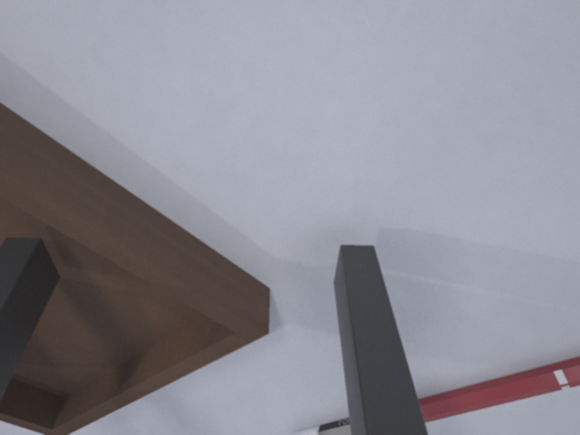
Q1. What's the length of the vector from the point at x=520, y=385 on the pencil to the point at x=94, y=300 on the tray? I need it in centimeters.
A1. I'd say 14.1 centimetres.

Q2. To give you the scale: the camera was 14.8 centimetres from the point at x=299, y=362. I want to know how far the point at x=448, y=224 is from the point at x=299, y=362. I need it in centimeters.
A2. I get 7.4 centimetres.

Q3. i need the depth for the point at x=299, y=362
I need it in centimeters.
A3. Depth: 14.8 centimetres.

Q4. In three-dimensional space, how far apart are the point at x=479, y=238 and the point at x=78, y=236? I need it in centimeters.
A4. Straight line: 9.3 centimetres.

